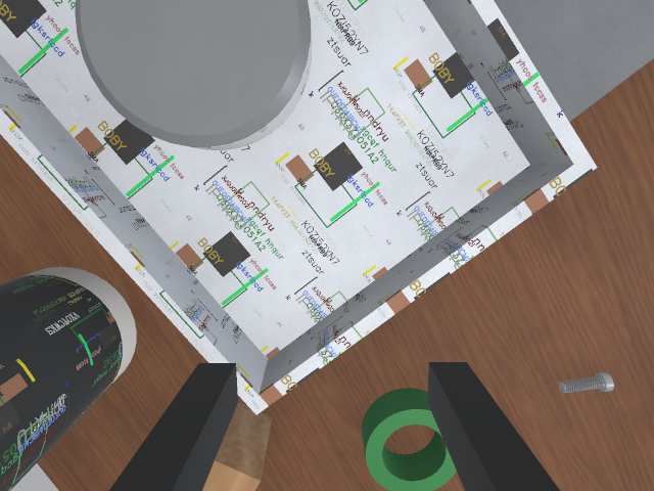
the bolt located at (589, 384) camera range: 8 inches
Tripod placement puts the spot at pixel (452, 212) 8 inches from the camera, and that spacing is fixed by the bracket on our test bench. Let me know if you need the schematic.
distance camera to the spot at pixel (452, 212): 8 inches
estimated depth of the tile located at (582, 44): 7 inches
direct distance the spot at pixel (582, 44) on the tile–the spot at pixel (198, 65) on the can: 7 inches
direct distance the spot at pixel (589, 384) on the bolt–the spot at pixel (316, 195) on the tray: 7 inches
